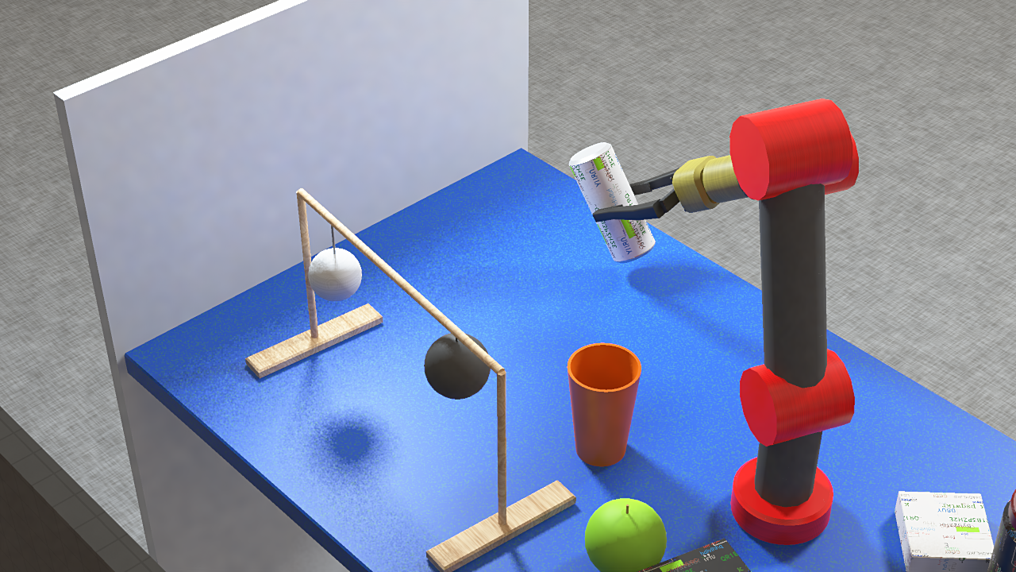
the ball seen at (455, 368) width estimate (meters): 0.06
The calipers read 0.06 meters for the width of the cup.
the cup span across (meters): 0.06
